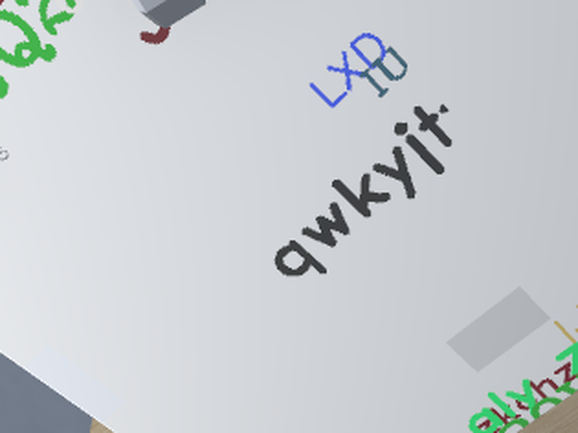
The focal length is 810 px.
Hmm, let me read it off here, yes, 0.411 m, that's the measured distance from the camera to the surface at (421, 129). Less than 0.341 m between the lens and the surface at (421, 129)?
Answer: nope
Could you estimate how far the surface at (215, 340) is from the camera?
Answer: 0.454 m
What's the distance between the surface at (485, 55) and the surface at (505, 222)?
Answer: 0.09 m
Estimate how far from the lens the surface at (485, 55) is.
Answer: 0.398 m
